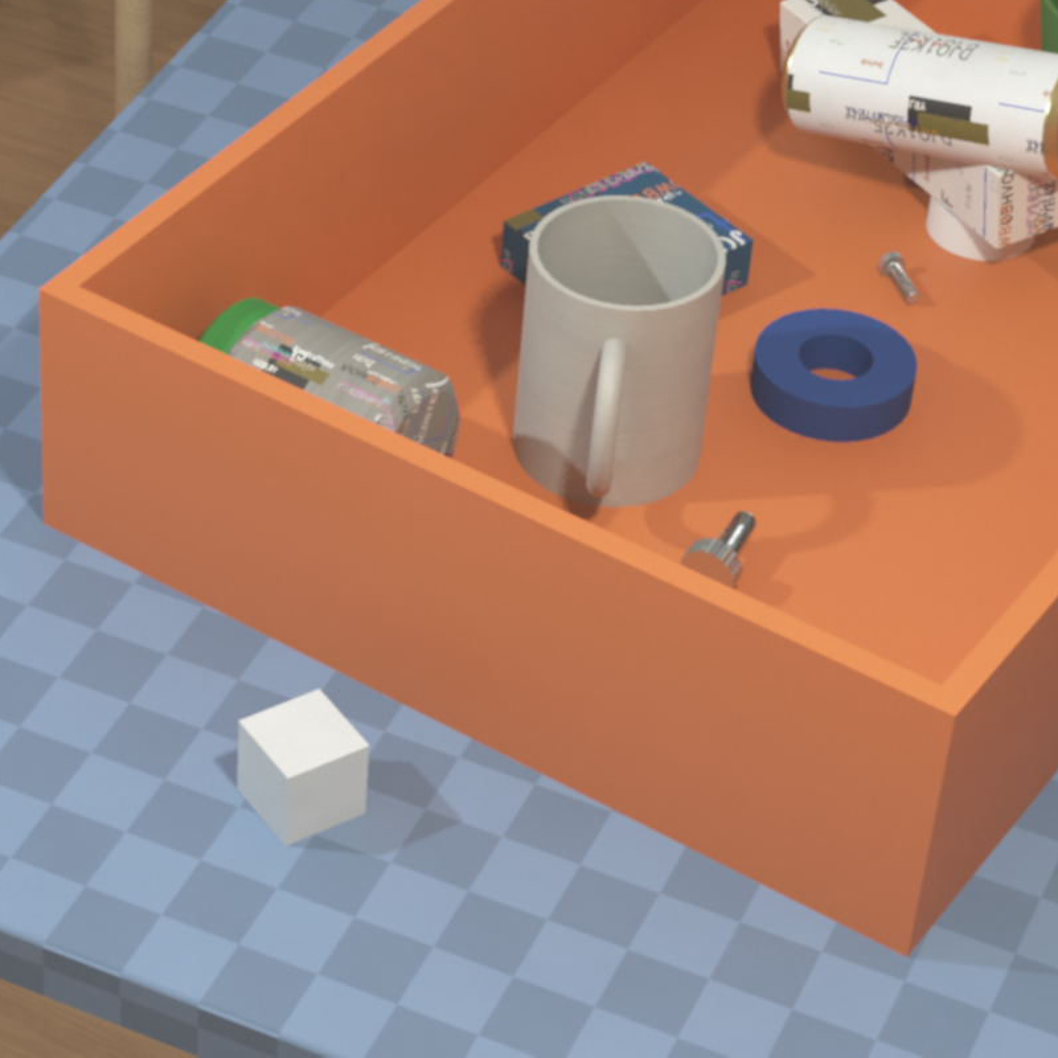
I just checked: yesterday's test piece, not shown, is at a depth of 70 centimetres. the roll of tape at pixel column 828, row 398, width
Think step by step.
Depth ≈ 154.1 cm
Edges: (752, 363), (913, 386)
Apparent size = √((913 - 752)² + (386 - 363)²) = 163 px
Focal length ≈ 3620 px
Physical size = depth · apparent size / focal length = 154.1 · 163 / 3620 = 6.9 cm
